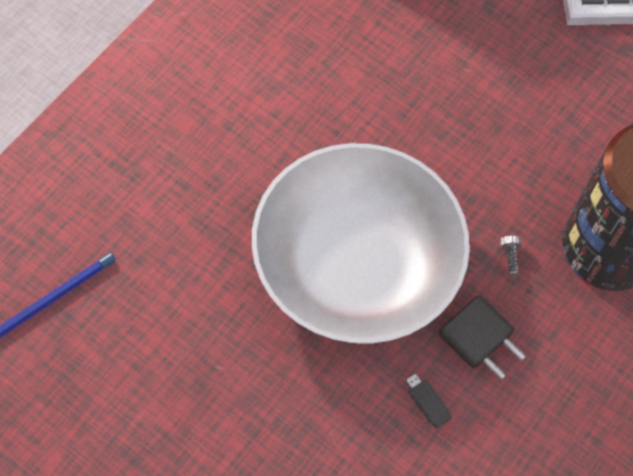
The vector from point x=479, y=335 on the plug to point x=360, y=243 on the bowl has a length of 101 millimetres.
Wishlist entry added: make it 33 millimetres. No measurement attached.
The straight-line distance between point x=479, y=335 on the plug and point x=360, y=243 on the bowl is 101 millimetres.
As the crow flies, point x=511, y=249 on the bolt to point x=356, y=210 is 108 millimetres.
